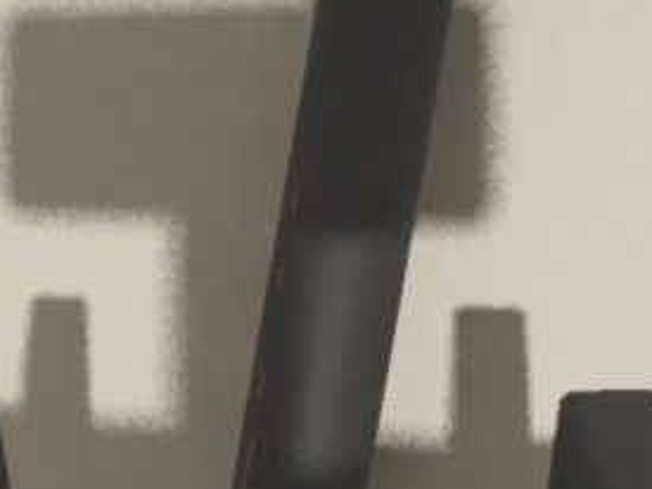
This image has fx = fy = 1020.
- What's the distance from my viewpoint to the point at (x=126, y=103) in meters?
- 0.135 m.
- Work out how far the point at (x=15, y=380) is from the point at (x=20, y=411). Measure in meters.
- 0.004 m.
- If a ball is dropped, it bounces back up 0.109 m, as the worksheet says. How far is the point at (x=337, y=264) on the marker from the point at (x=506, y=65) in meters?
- 0.034 m.
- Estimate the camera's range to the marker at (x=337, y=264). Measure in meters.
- 0.111 m.
